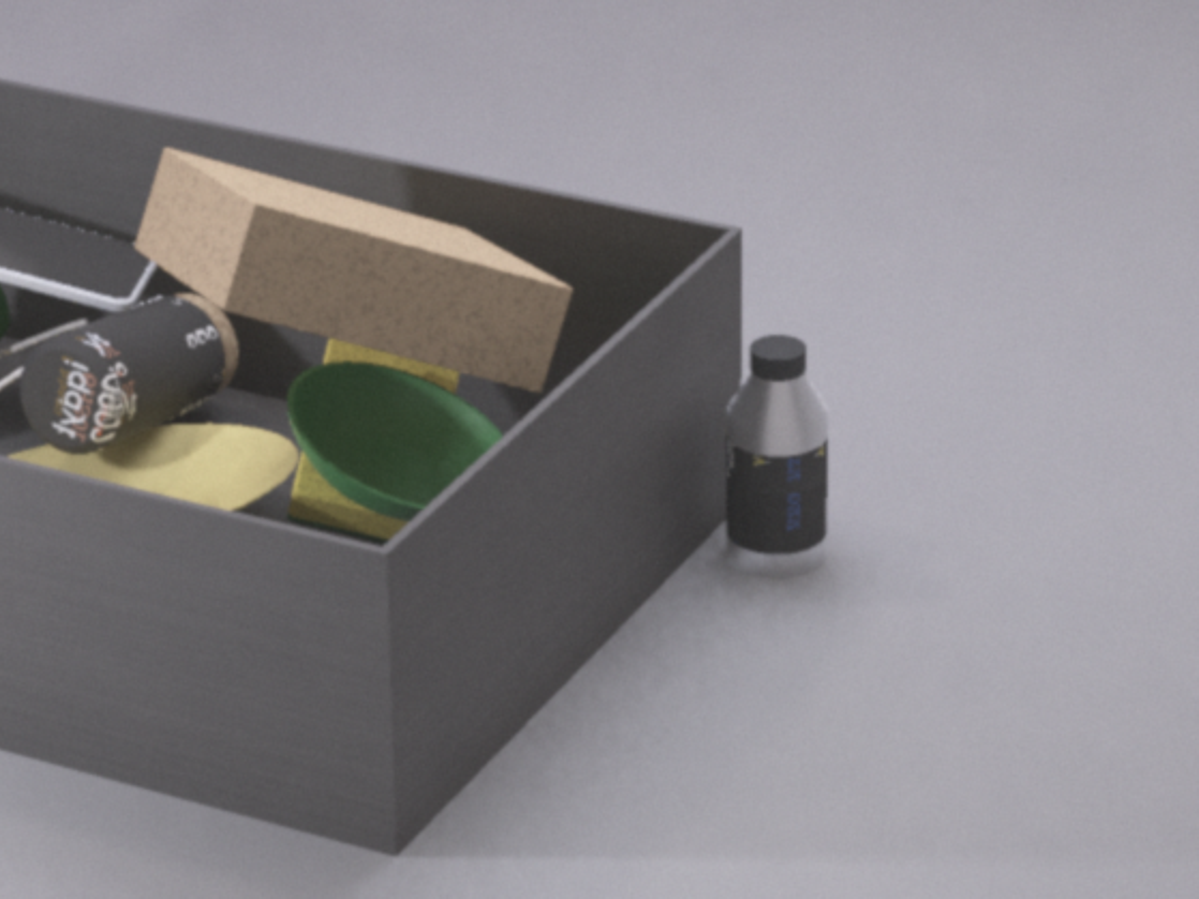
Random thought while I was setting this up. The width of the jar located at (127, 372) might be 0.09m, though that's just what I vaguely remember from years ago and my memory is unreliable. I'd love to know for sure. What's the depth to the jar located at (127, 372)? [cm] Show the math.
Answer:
Physical span ≈ 6.4 cm
Opposite edges: (106, 319), (152, 425)
Span in the image = √((152 - 106)² + (425 - 319)²) = 116 px
Focal length ≈ 4790 px
Depth = focal length × physical span / span in the image = 4790 × 6.4 / 116 = 264.3 cm
